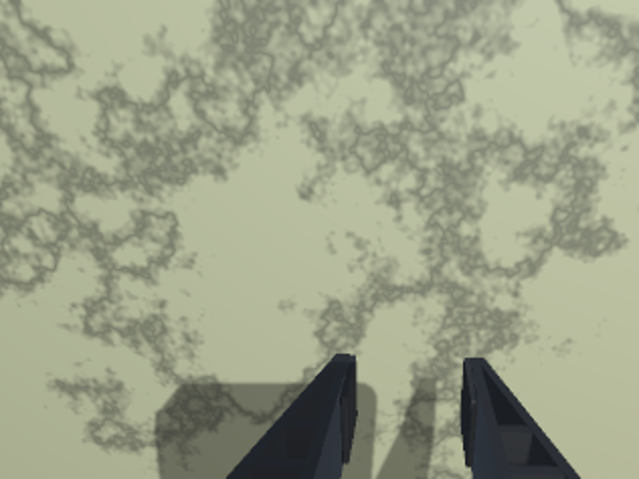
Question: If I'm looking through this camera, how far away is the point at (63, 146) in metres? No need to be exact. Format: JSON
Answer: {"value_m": 0.14}

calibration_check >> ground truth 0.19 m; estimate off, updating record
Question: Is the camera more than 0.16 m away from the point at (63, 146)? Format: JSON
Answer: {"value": true}

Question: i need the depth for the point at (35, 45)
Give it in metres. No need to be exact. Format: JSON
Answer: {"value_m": 0.18}

